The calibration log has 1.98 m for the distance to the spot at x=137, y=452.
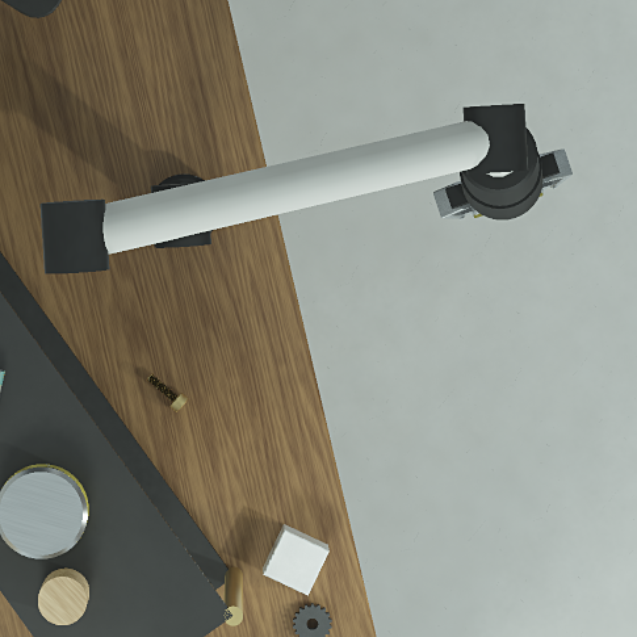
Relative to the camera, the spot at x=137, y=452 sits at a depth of 1.98 m.
